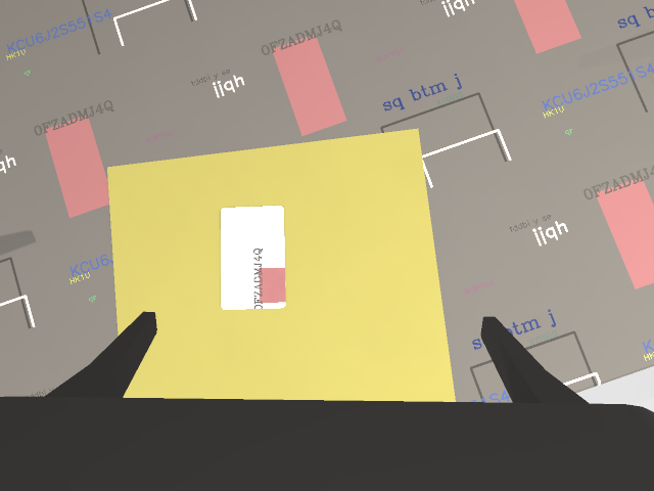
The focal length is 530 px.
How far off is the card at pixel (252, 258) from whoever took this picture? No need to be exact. 44cm.
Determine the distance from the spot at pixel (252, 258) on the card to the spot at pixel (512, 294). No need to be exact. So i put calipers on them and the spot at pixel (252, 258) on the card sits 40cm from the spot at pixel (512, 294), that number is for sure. 40cm.
